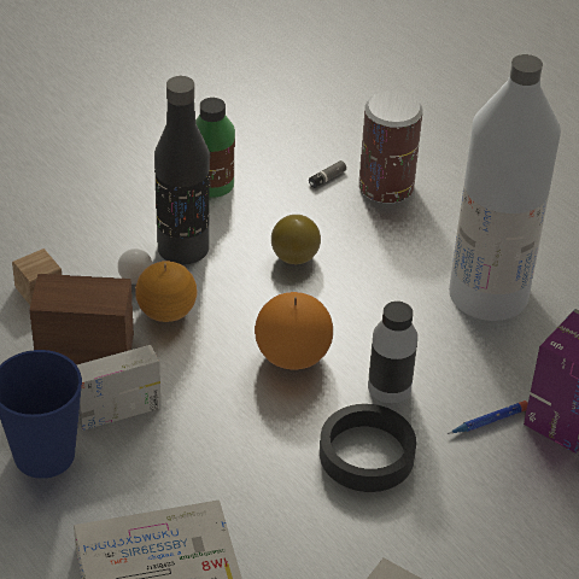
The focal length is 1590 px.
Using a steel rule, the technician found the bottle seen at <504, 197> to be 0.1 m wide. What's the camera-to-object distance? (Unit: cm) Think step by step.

Physical span ≈ 10.0 cm (from the question)
Edges: (464, 180), (547, 194)
Apparent span = sqrt((547 - 464)^2 + (194 - 180)^2) = 84 px
Distance = focal length * physical span / apparent span = 1590 * 10.0 / 84 = 189.3 cm
